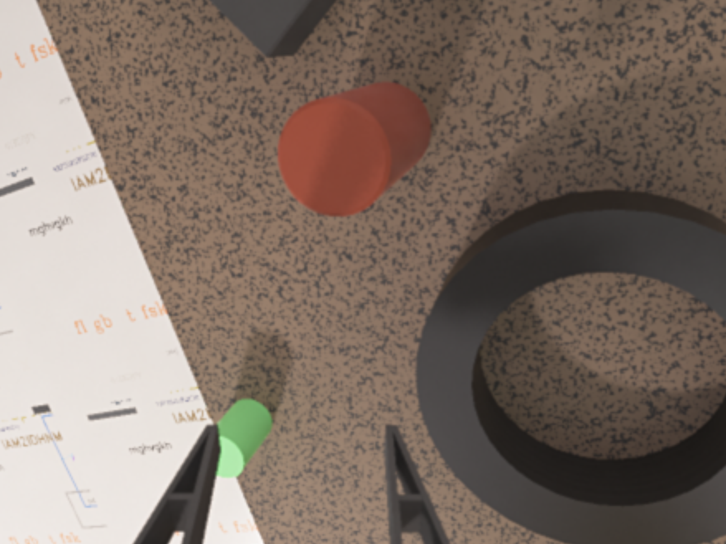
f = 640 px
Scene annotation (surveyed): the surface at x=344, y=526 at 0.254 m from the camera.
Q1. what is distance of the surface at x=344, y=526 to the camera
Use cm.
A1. 25.4 cm

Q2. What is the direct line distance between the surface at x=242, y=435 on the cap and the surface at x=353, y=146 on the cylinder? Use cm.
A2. 12.6 cm

